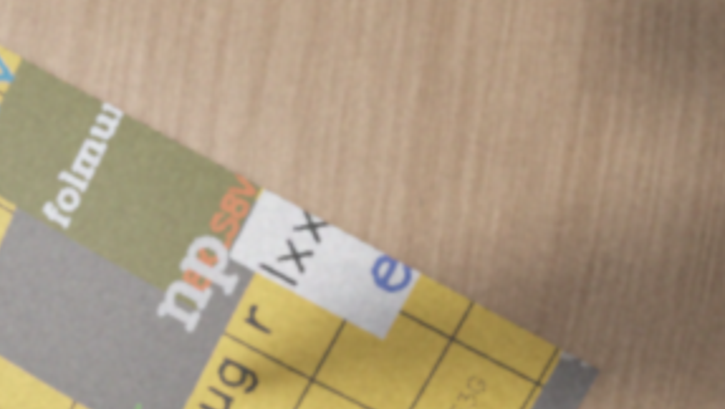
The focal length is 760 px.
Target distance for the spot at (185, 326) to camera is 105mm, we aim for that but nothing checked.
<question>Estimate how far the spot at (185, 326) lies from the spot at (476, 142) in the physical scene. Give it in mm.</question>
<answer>83mm.</answer>
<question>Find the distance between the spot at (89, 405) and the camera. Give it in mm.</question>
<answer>181mm.</answer>
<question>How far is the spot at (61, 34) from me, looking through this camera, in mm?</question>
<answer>177mm.</answer>
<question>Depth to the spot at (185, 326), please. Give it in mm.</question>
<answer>180mm.</answer>
